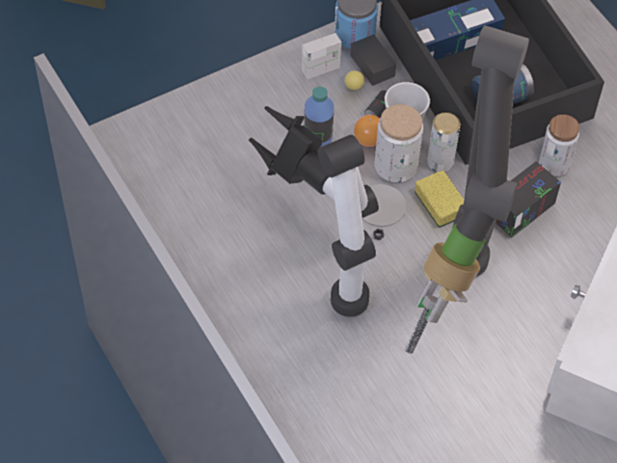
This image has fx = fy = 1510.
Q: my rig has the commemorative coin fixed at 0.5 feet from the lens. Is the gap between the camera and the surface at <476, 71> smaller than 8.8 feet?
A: No
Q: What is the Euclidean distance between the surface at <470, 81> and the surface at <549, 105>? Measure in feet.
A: 0.7 feet
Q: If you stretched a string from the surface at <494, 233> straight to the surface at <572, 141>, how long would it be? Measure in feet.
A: 0.8 feet
